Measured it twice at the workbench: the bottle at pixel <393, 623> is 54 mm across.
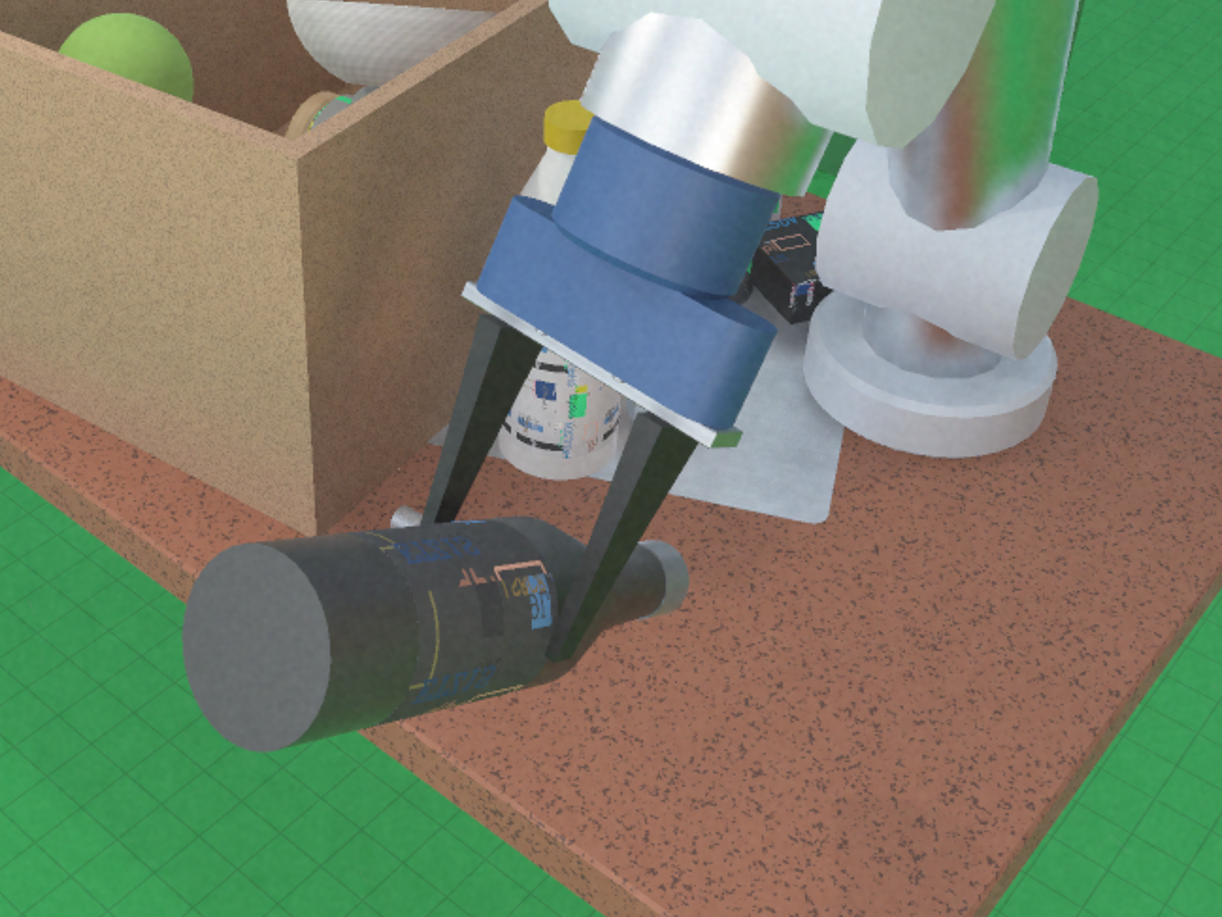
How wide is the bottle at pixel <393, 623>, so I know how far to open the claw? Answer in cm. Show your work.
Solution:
Real span ~ 5.4 cm (from the question)
No estimate is needed, so the answer is 5.4 cm.
